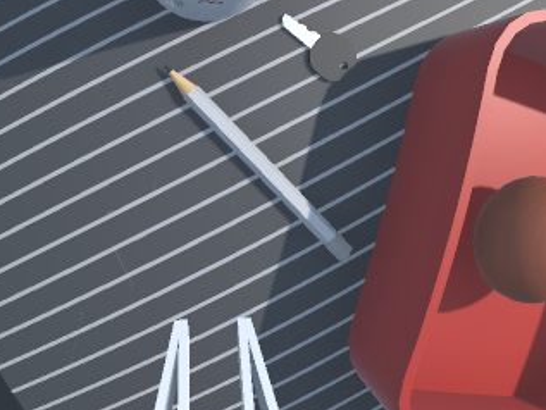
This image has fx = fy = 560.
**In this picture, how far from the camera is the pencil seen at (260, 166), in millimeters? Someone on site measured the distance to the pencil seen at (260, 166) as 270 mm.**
270 mm

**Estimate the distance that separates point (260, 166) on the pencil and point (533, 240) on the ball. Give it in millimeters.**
136 mm

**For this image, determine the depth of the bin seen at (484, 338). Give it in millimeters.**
318 mm

